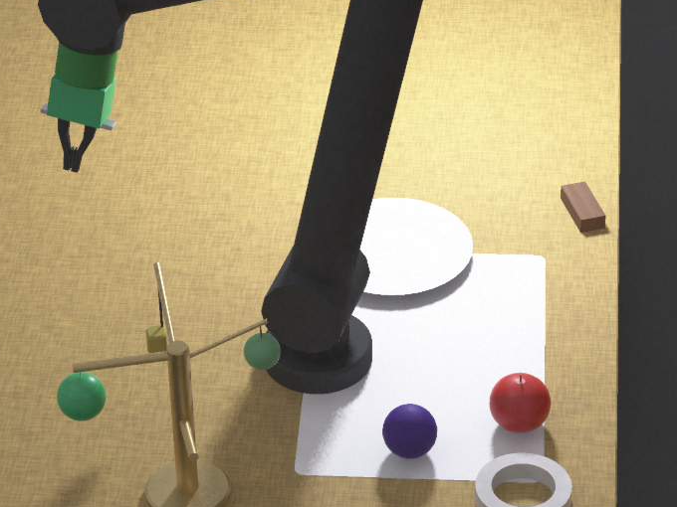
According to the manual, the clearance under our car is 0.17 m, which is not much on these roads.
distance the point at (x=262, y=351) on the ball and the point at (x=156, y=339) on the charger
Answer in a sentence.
It comes to 0.22 m.
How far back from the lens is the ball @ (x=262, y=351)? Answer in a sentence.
It's roughly 3.02 m from the lens.
